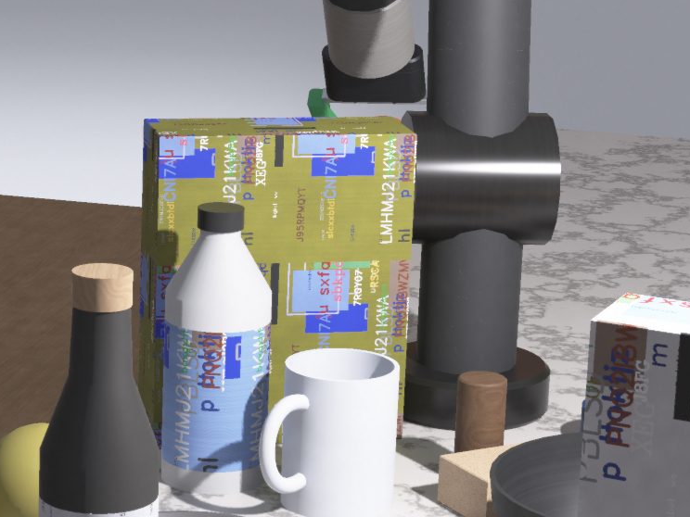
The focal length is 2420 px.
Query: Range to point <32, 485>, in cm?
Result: 143
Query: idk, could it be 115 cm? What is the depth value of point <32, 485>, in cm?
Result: 143
